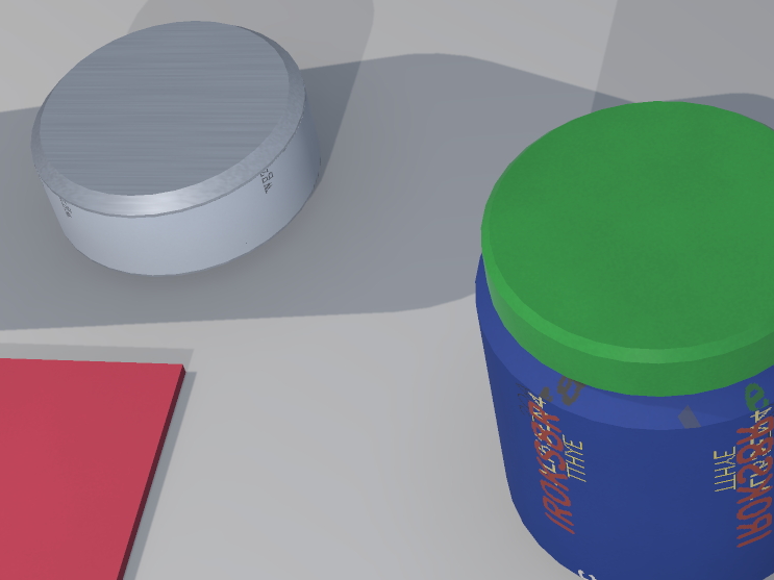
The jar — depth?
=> That's 12.9 inches.
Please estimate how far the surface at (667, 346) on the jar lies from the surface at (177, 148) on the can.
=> Estimated: 7.8 inches.
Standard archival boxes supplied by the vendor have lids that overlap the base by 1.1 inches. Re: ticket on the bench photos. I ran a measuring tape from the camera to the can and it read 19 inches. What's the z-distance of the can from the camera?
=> The camera is 19 inches from the can.
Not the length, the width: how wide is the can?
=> 3.2 inches wide.
